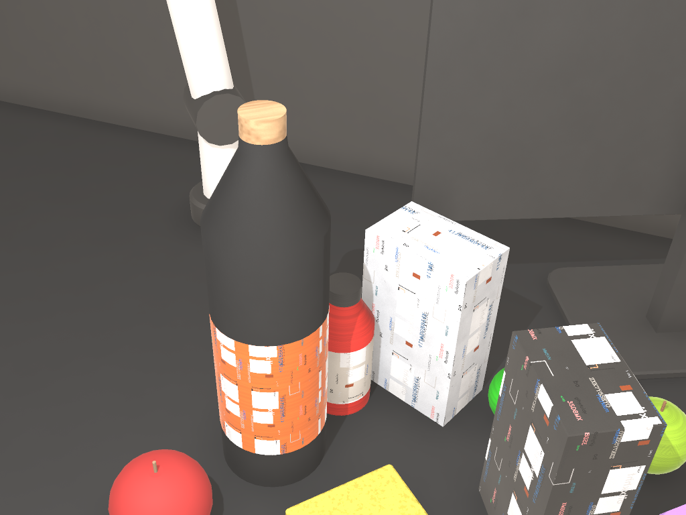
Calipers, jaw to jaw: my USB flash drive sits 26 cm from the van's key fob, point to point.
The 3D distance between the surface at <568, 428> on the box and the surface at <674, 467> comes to 22 cm.
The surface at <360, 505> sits 56 cm from the camera.
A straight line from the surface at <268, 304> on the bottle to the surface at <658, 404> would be 34 cm long.
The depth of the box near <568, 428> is 44 cm.
